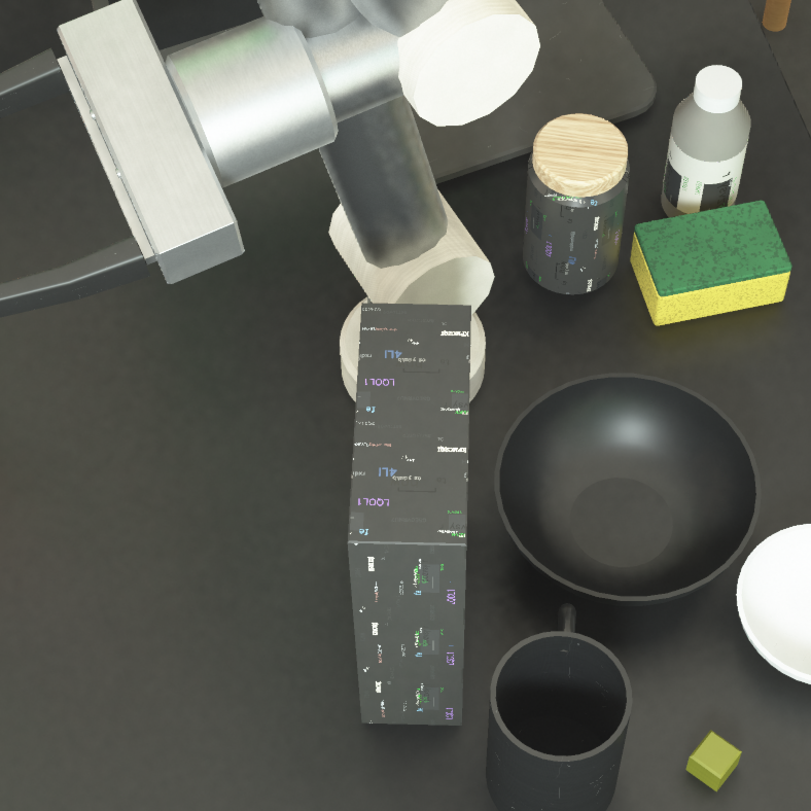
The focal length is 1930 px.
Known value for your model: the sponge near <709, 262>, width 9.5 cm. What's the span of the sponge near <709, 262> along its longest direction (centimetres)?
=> about 13.7 cm
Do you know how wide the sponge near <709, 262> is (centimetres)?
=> 9.5 cm
